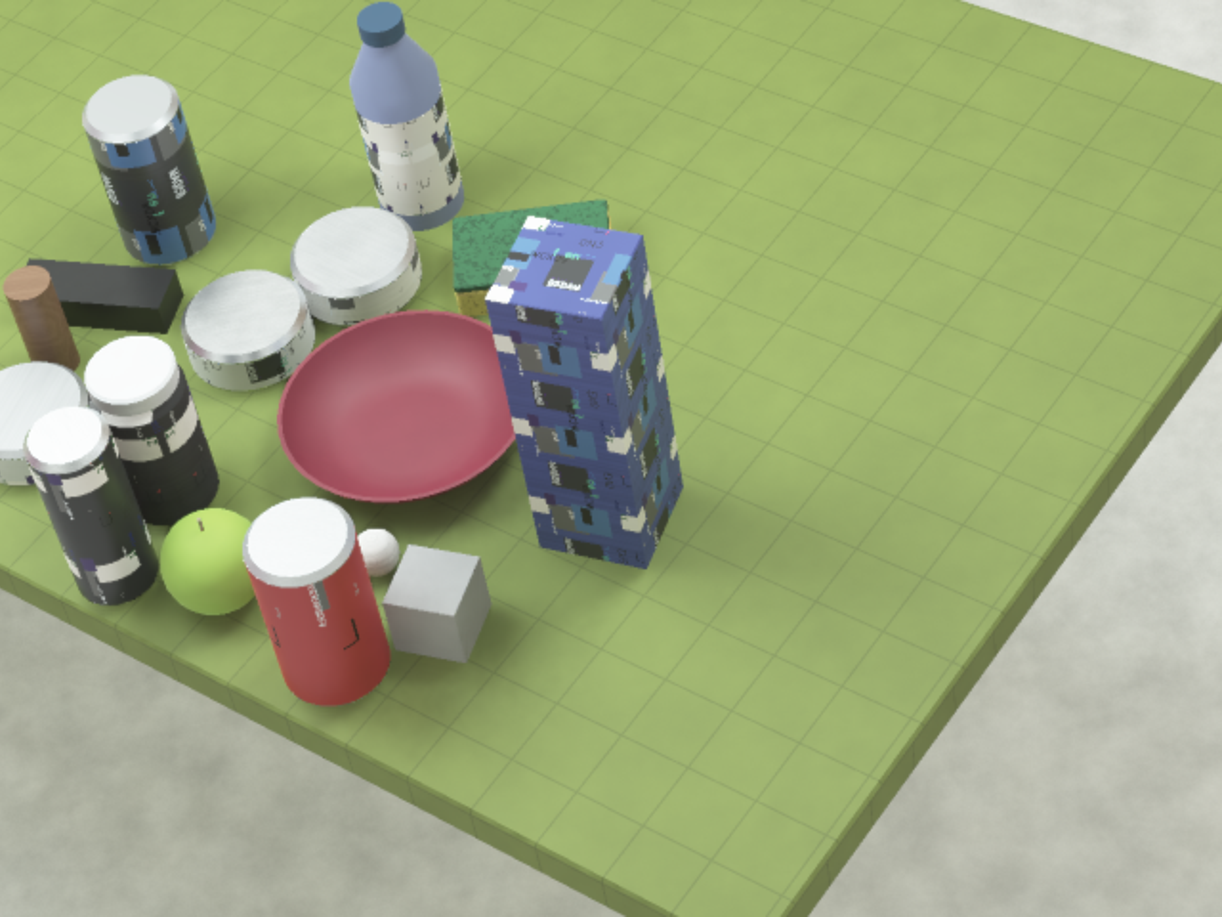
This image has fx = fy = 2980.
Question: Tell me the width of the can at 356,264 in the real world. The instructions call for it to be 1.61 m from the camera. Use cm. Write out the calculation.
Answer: Distance from the camera: about 196.7 cm
Endpoints: (297, 283), (415, 246)
Size in pixels = sqrt((415 - 297)^2 + (283 - 246)^2) = 124 px
Real size = distance from the camera * size in pixels / focal length = 196.7 * 124 / 2980 = 8.2 cm
